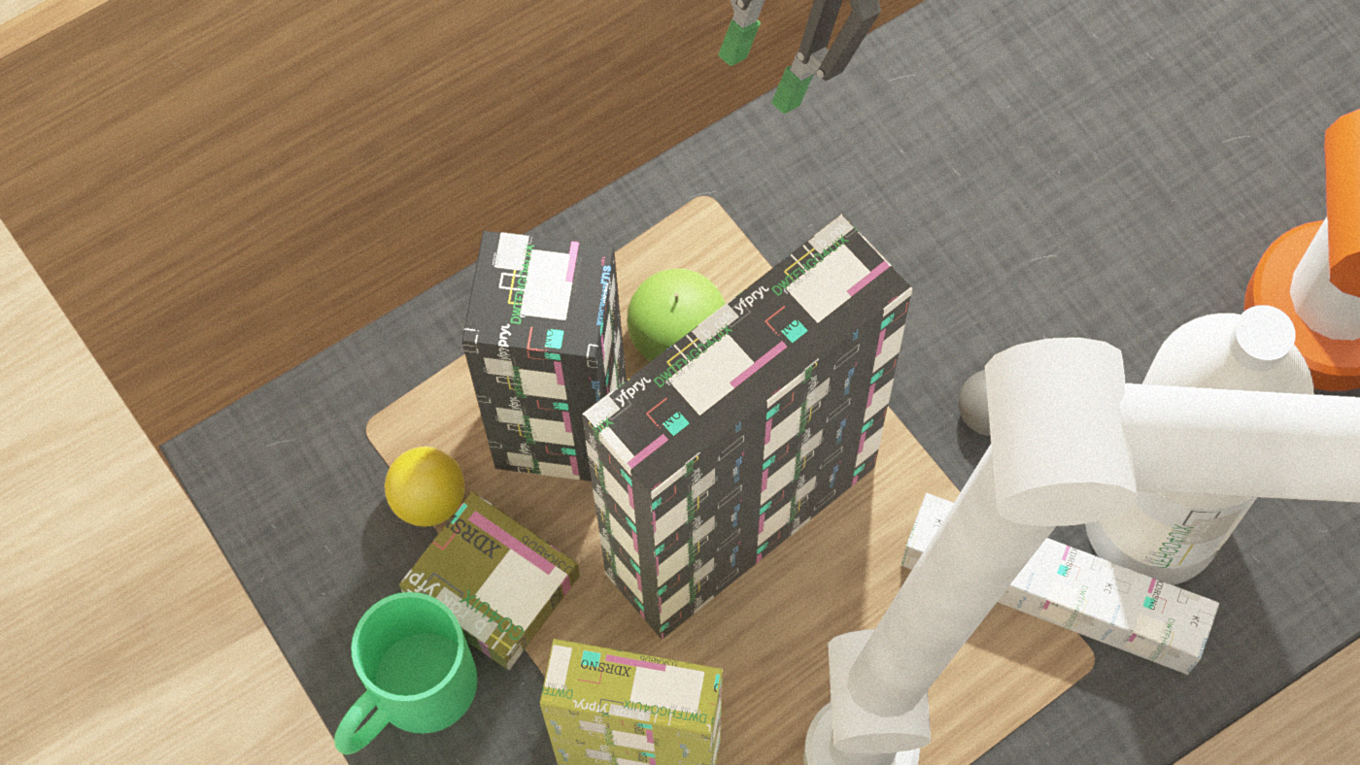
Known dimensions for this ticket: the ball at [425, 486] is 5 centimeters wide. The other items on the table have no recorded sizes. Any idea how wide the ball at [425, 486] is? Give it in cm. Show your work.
True size = 5.0 cm (as stated)
There's nothing to calculate: the width is 5.0 cm.
